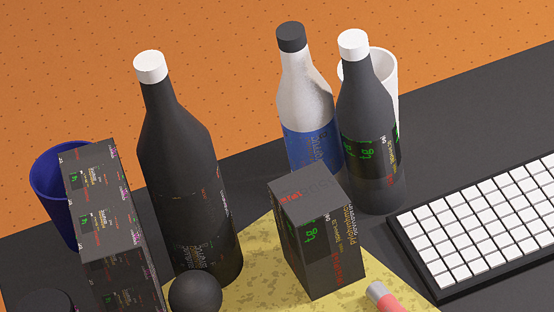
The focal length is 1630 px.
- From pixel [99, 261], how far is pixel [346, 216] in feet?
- 0.9 ft
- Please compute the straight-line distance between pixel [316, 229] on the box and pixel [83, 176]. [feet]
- 0.8 ft
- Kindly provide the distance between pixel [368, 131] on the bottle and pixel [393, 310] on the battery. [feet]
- 0.6 ft
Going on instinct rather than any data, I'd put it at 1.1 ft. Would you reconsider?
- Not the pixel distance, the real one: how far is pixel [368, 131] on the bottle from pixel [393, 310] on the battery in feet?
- 0.6 ft
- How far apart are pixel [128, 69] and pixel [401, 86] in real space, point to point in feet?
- 1.7 ft
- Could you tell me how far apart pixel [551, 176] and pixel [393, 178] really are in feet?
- 0.6 ft
